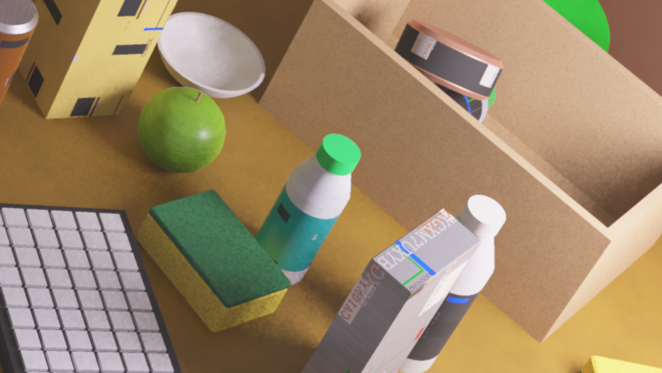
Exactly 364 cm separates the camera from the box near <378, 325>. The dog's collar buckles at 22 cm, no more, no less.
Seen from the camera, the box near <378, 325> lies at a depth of 364 cm.
